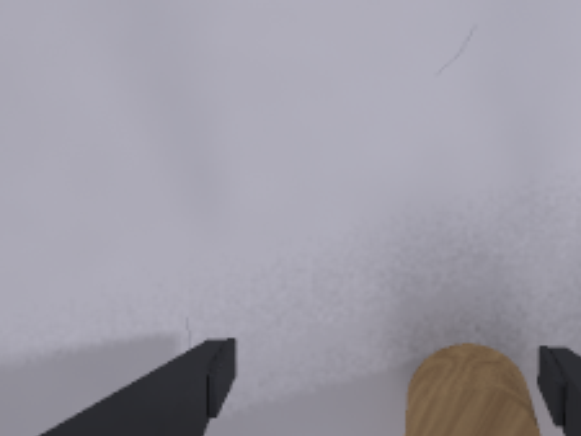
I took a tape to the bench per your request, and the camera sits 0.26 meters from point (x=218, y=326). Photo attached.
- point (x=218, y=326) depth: 0.26 meters
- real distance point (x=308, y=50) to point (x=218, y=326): 0.09 meters
